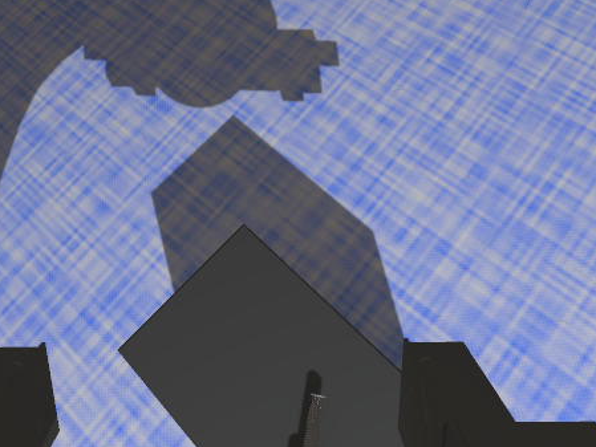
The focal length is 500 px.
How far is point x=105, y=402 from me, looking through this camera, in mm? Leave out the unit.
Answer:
260
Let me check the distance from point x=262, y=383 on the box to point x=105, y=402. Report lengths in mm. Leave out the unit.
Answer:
133
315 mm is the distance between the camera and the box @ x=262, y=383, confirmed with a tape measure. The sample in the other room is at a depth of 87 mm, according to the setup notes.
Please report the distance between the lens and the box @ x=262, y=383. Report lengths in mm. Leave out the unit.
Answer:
315
